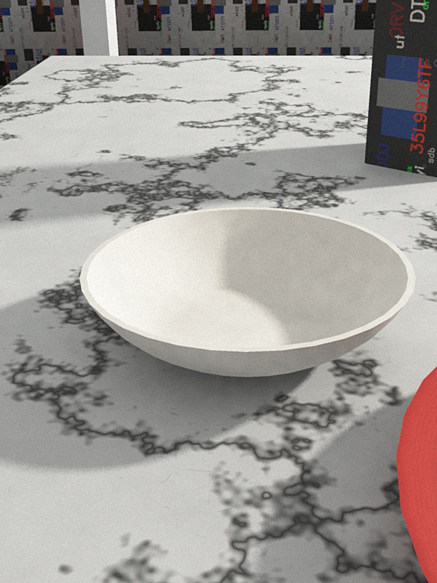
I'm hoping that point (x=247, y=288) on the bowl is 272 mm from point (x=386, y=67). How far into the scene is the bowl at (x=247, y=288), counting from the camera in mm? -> Roughly 387 mm.
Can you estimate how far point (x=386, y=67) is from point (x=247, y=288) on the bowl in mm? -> Roughly 239 mm.
